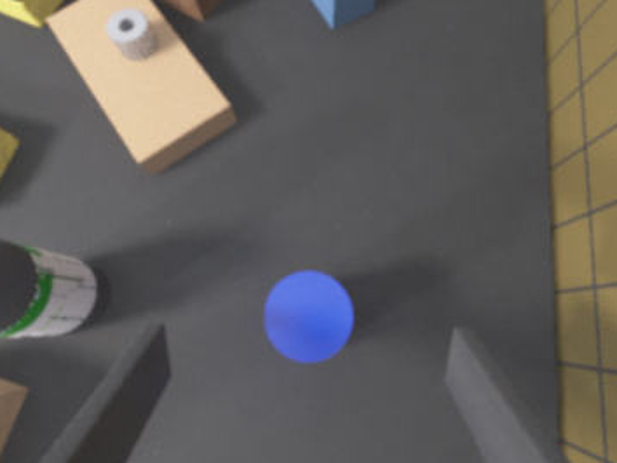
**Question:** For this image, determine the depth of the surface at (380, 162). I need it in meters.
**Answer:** The camera is 0.228 meters from the surface at (380, 162).

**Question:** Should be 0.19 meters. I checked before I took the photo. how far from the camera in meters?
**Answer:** 0.19 meters, going by the figure you gave.

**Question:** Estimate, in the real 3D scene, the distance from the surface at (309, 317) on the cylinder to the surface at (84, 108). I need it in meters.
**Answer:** It comes to 0.186 meters.

